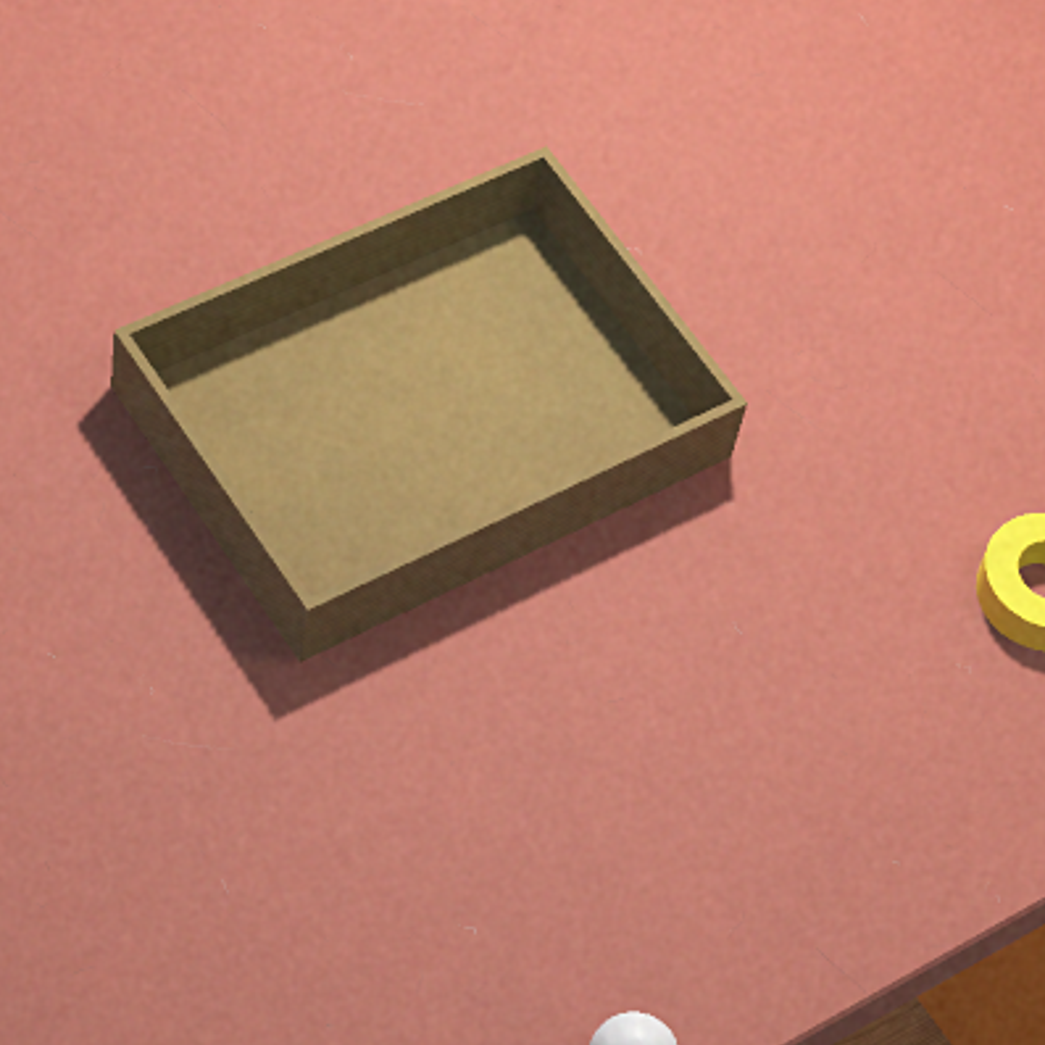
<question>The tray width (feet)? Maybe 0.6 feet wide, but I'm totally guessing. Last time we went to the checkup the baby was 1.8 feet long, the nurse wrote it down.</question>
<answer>0.8 feet</answer>
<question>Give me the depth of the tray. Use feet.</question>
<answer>5.6 feet</answer>
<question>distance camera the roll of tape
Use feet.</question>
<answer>5.4 feet</answer>
